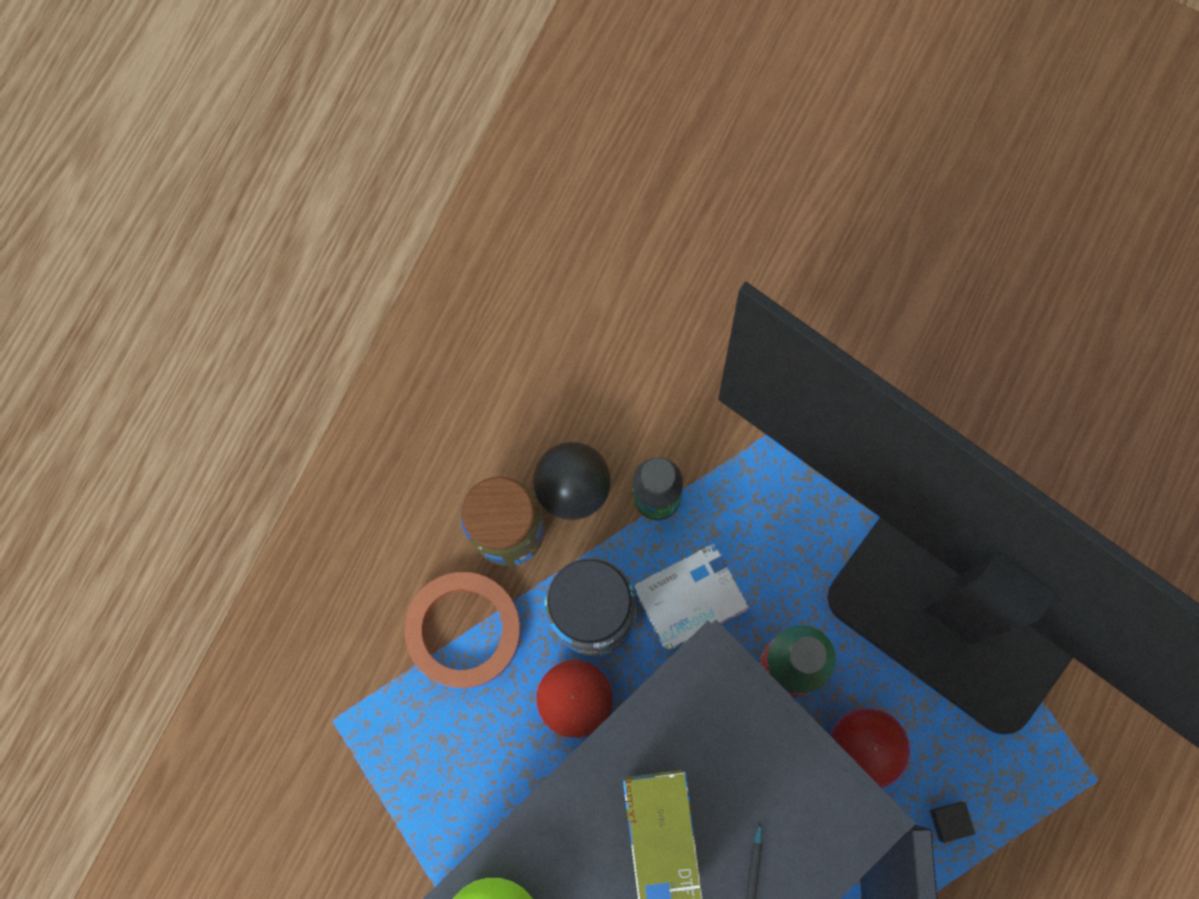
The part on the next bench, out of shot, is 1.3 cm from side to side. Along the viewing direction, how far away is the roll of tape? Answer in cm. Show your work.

Actual size ≈ 10.9 cm
Opposite edges: (405, 630), (521, 630)
Size in pixels = 521 - 405 = 116 px
Focal length ≈ 1660 px
Distance from the camera = focal length * actual size / size in pixels = 1660 * 10.9 / 116 = 156.0 cm
